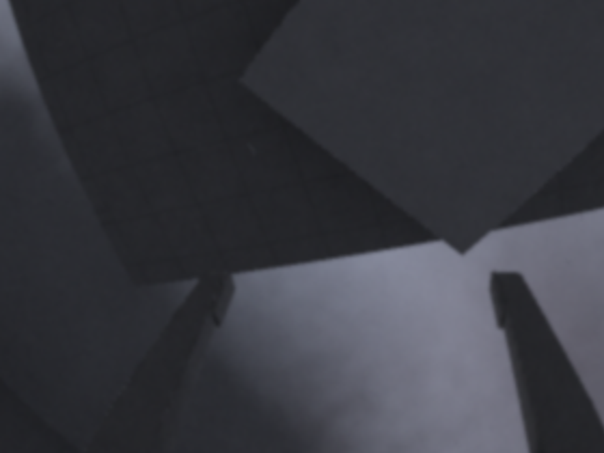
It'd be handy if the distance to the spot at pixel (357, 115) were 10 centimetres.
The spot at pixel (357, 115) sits 21 centimetres from the camera.
